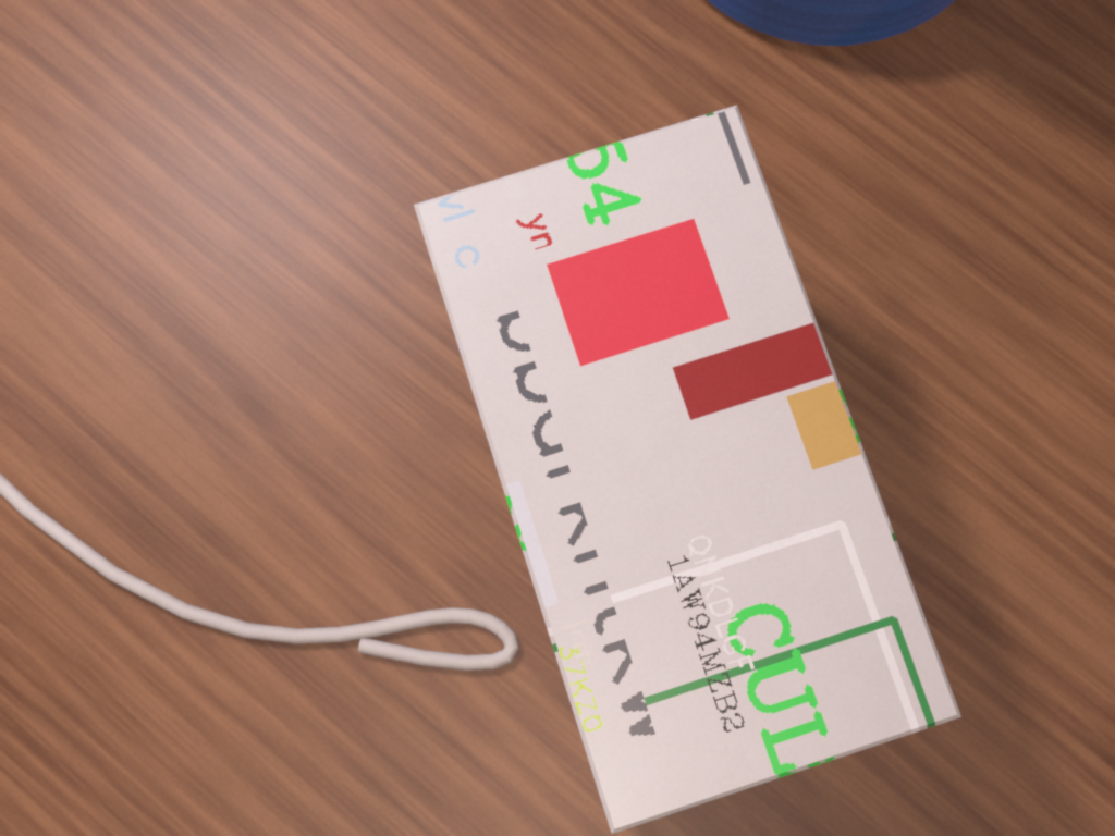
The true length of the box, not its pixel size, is 12.5 cm.
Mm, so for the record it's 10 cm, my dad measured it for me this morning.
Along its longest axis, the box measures 10 cm.
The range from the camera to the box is 17.9 cm.
